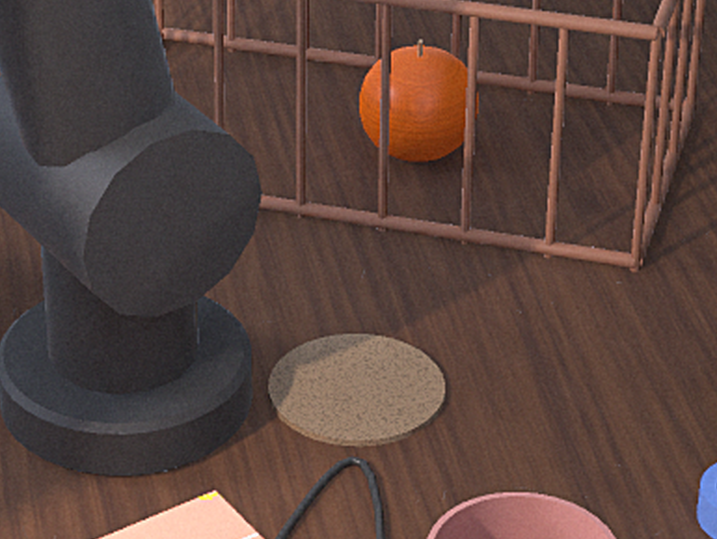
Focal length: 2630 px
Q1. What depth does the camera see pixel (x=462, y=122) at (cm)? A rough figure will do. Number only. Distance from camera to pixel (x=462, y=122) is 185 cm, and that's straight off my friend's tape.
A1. 185

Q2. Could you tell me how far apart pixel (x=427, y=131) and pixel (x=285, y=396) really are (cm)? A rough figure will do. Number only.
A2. 27

